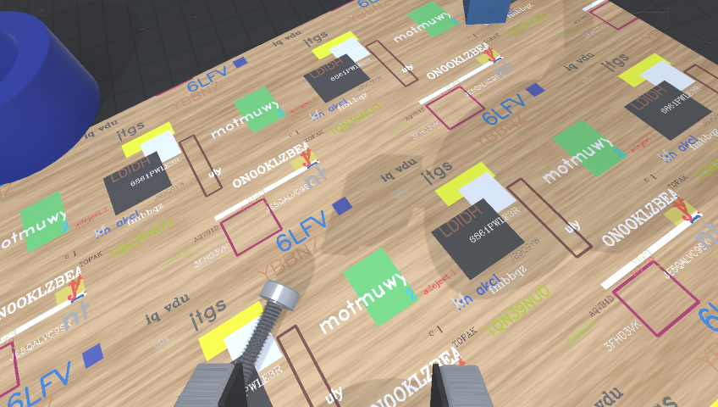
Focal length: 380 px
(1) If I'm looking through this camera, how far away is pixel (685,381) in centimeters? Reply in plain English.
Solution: It's roughly 16.9 cm from the lens.
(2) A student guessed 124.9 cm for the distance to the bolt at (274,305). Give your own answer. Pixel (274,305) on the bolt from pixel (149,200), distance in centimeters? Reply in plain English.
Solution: I get 11.7 cm.
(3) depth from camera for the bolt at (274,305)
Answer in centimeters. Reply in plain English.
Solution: Roughly 18.9 cm from the viewpoint.
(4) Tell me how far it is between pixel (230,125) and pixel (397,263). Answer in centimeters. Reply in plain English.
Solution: Around 15.2 cm, point to point.
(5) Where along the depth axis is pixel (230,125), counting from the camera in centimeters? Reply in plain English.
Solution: The depth is 26.4 cm.
